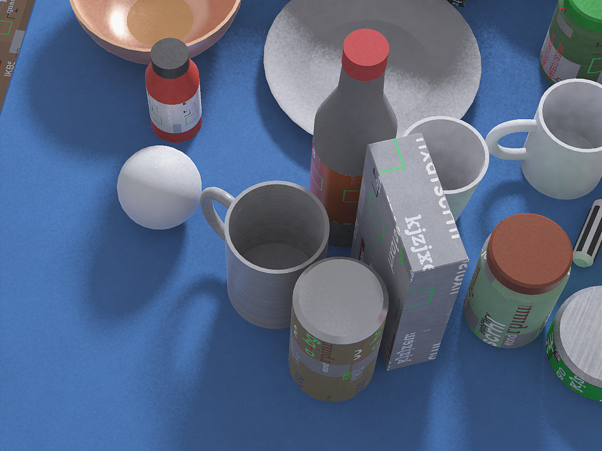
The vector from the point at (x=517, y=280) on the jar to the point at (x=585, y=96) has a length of 216 millimetres.
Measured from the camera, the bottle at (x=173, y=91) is 976 millimetres away.
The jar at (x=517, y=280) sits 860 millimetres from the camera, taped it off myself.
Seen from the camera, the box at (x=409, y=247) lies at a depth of 800 millimetres.
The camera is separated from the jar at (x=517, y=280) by 860 millimetres.
